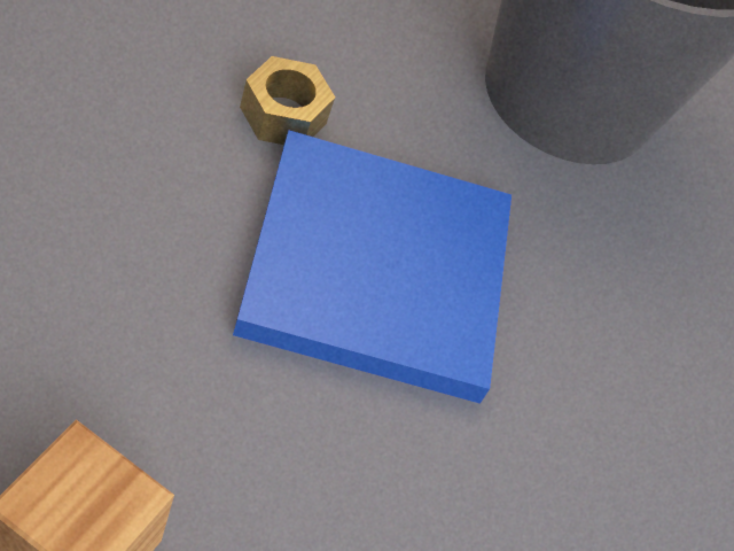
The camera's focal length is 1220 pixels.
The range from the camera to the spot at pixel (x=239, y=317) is 35cm.
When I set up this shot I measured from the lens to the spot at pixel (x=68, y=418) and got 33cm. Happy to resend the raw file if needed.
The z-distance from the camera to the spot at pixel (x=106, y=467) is 29cm.
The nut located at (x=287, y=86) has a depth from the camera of 41cm.
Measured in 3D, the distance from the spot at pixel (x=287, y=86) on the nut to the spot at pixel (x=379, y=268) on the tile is 8cm.
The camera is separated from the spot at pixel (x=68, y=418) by 33cm.
